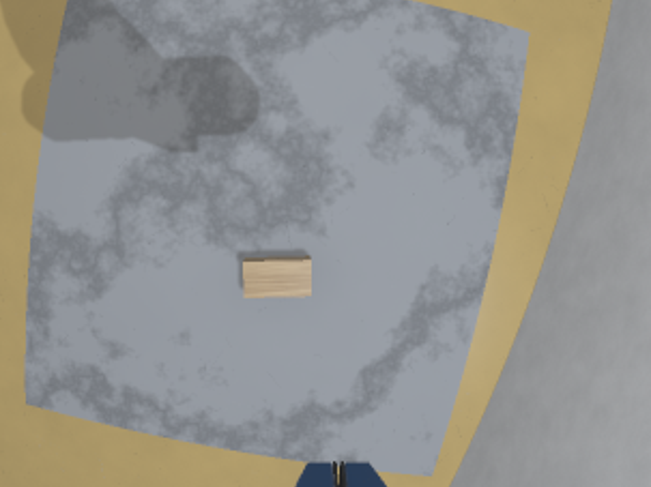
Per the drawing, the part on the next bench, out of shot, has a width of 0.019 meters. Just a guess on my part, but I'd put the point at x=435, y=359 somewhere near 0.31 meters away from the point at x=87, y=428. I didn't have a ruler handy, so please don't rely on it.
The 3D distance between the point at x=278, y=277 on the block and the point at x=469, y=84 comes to 0.215 meters.
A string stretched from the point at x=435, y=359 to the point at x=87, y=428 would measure 0.316 meters.
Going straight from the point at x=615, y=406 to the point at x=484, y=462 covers 0.387 meters.
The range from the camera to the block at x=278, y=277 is 0.398 meters.
